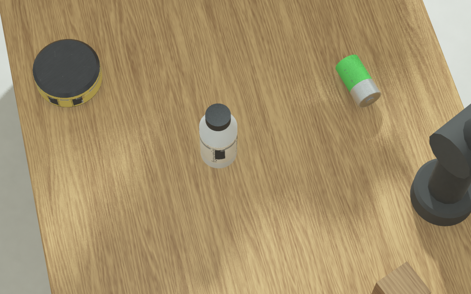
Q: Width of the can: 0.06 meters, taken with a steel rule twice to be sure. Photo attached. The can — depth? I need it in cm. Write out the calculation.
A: Actual span = 6.0 cm (given)
Opposite edges: (35, 82), (99, 63)
Span in the image = √((99 − 35)² + (82 − 63)²) = 67 px
Focal length ≈ 1040 px
Distance = focal length × actual span / span in the image = 1040 × 6.0 / 67 = 93.1 cm
